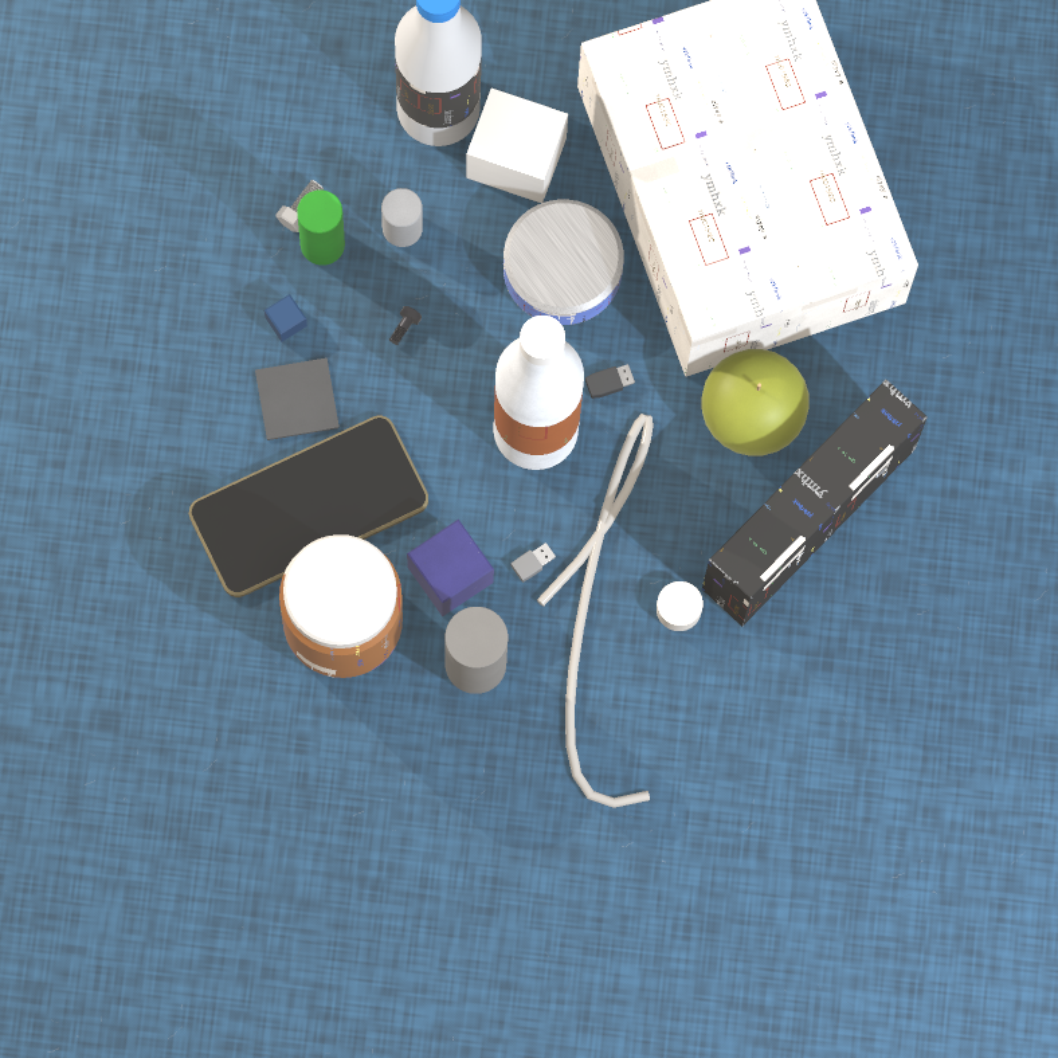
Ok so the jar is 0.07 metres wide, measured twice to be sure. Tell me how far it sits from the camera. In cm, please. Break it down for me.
Real span ~ 7.0 cm, as given
Edges: (280, 610), (401, 601)
Apparent span = sqrt((401 - 280)**2 + (610 - 601)**2) = 121 px
Focal length ~ 4640 px
Distance from the camera = focal length * real span / apparent span = 4640 * 7.0 / 121 = 268.4 cm
